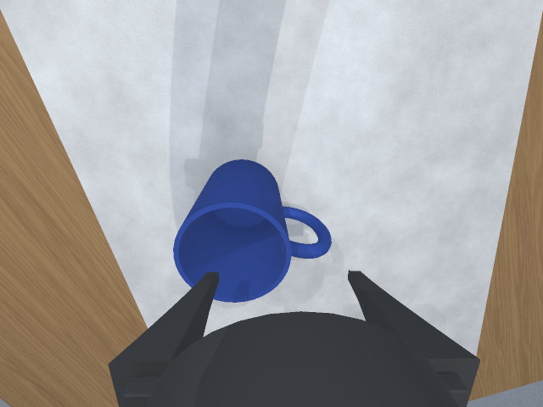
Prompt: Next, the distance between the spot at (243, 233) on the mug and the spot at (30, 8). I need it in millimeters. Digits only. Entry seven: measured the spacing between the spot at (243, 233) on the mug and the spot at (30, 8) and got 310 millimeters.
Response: 310

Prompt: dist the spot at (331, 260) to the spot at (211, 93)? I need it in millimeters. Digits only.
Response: 270

